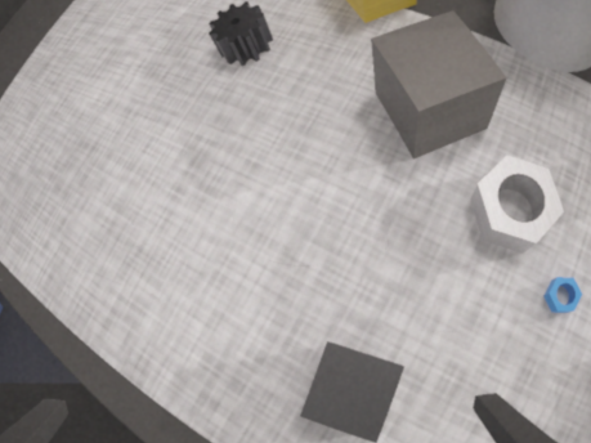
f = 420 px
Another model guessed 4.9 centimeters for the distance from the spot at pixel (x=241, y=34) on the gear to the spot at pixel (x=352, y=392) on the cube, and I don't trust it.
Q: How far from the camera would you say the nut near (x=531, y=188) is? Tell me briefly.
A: 18.5 centimeters, roughly.
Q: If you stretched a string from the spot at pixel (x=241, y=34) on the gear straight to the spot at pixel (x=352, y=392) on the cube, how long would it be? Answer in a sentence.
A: I get 20.3 centimeters.
